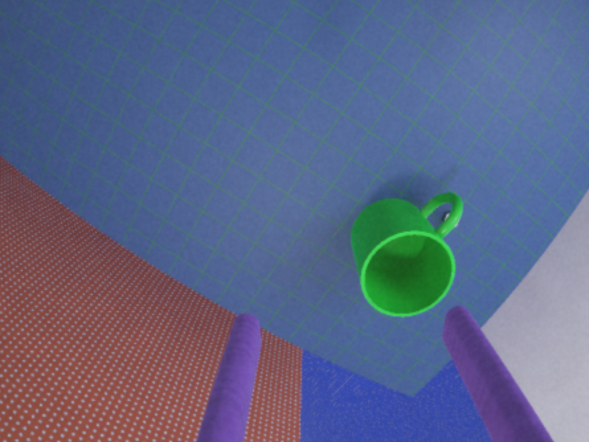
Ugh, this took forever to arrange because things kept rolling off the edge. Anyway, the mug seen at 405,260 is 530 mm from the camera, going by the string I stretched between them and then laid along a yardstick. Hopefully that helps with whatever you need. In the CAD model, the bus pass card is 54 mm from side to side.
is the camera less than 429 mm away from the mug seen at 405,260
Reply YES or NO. NO
